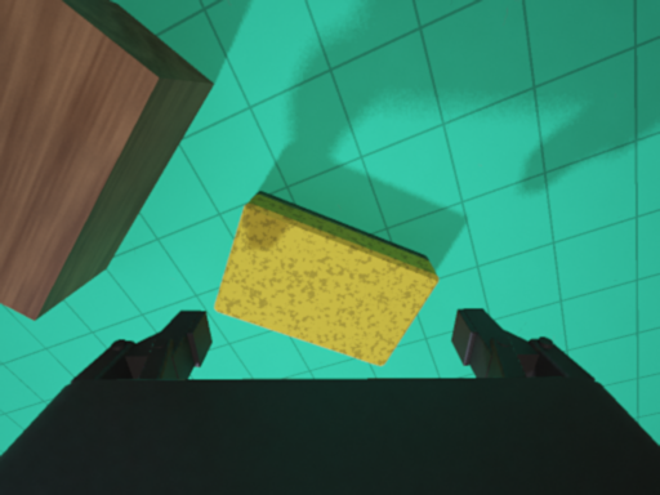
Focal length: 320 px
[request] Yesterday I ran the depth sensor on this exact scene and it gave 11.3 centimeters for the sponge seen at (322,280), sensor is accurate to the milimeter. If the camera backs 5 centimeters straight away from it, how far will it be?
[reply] 16.3 centimeters
